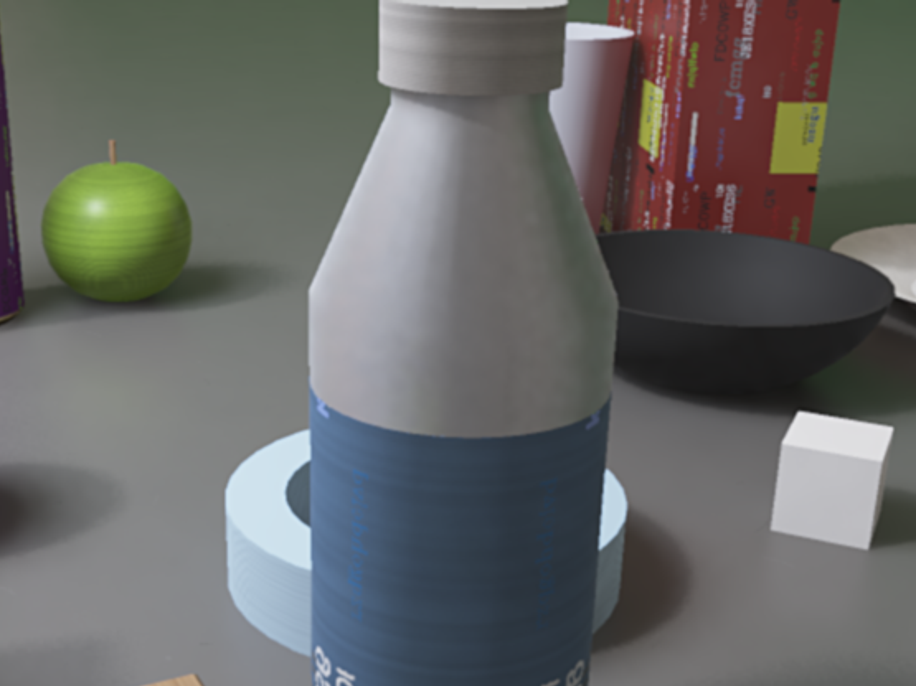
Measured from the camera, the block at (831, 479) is 39 cm away.
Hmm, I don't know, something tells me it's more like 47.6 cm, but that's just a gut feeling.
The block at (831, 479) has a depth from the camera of 39 cm.
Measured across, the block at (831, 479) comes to 2.9 cm.
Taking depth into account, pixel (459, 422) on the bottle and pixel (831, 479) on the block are 20.8 cm apart.
